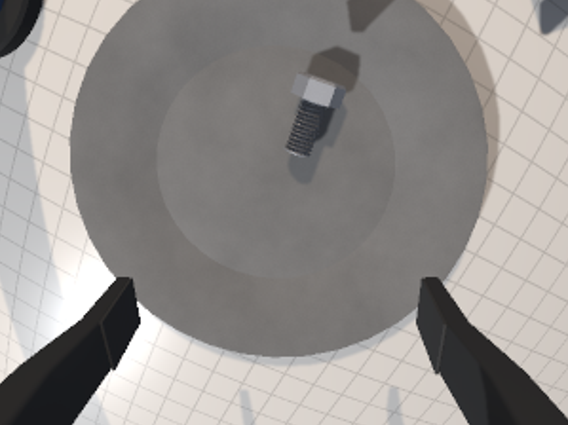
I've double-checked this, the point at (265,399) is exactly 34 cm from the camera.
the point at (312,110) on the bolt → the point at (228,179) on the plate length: 6.9 cm
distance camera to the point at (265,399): 34 cm
